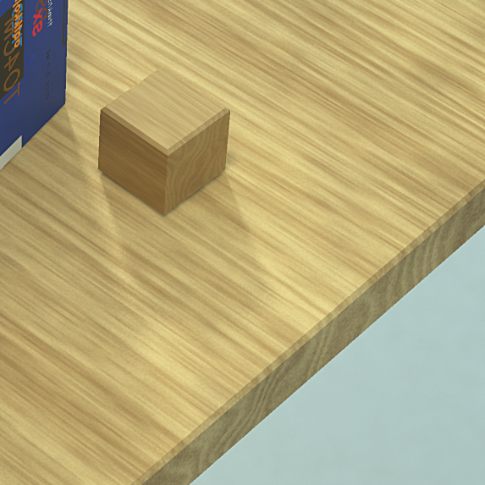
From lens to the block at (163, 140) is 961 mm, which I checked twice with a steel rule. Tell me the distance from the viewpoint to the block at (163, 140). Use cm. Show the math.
Distance ≈ 96.1 cm (given)
There's nothing to calculate: the depth is 96.1 cm.
